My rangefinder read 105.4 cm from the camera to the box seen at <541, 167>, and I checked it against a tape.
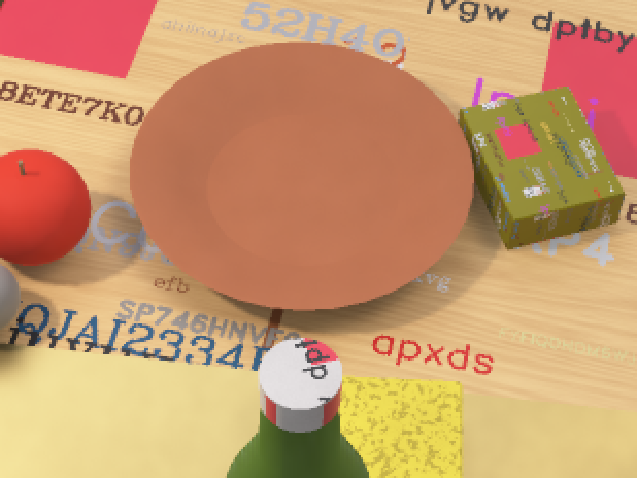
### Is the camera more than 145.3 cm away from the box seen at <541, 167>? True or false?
false

